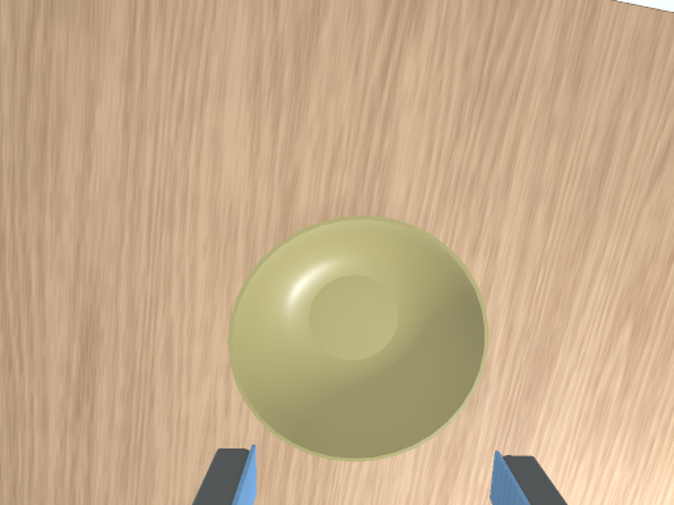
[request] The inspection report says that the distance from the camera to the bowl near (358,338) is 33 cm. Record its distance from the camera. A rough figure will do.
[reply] 33 cm
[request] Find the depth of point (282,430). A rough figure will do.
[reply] 28 cm
